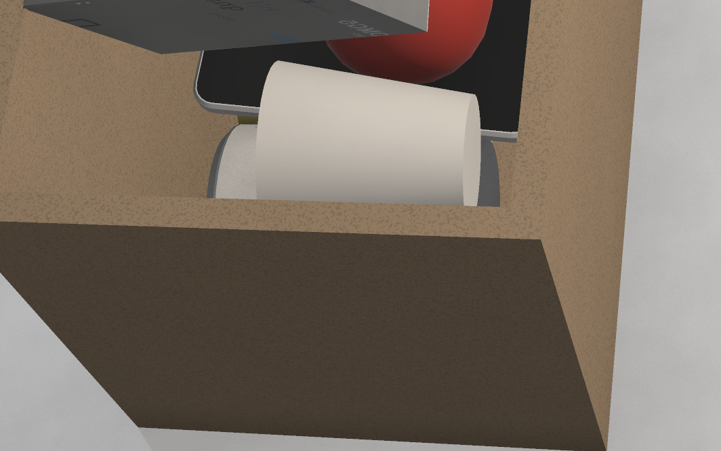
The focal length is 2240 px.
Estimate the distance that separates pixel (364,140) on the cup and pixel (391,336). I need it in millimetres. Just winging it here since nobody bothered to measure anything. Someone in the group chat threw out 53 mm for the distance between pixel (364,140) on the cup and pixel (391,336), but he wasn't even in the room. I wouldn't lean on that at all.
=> 74 mm
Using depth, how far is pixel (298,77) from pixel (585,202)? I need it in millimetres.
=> 119 mm
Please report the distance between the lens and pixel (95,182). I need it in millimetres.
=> 859 mm
